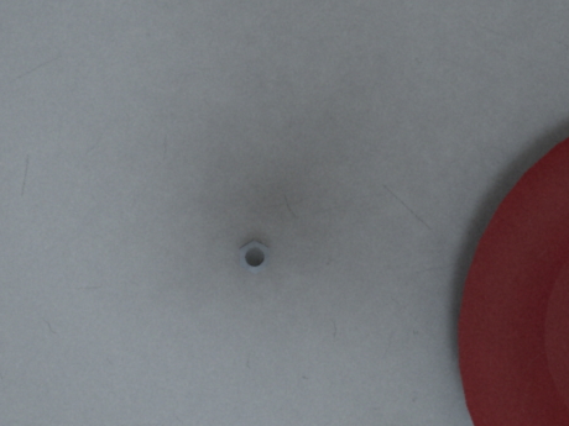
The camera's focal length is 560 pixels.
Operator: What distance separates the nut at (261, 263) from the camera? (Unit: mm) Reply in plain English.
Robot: Around 240 millimetres.
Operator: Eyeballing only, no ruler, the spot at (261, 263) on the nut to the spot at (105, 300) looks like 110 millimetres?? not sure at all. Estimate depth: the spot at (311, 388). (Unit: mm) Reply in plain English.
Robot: The camera is 250 millimetres from the spot at (311, 388).
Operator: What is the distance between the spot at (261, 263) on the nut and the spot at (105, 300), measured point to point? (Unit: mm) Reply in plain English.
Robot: roughly 70 millimetres
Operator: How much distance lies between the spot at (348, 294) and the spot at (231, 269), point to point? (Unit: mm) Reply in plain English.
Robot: Estimated: 53 millimetres.
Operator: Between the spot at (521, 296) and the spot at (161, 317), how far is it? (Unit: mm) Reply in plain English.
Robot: It comes to 158 millimetres.
